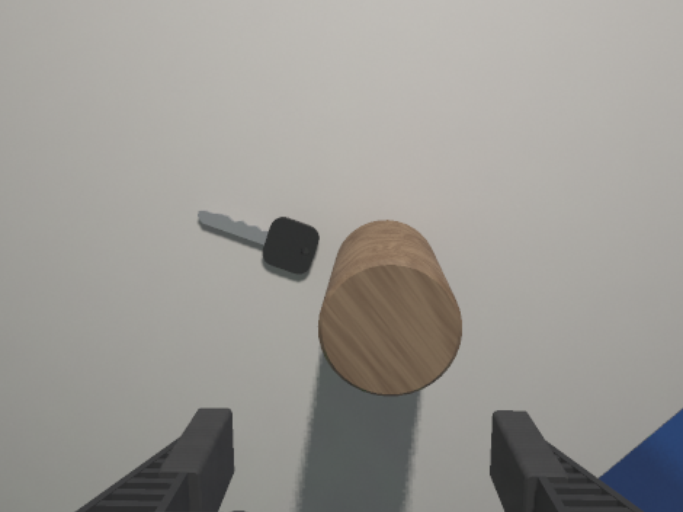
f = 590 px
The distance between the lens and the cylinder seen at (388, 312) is 19.2 centimeters.
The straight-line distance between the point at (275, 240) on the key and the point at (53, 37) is 13.3 centimeters.
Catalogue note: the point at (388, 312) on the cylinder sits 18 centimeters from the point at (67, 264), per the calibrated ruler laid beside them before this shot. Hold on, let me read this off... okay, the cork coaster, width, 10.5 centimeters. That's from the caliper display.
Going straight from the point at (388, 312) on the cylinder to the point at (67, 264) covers 18 centimeters.
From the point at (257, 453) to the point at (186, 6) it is 22.1 centimeters.
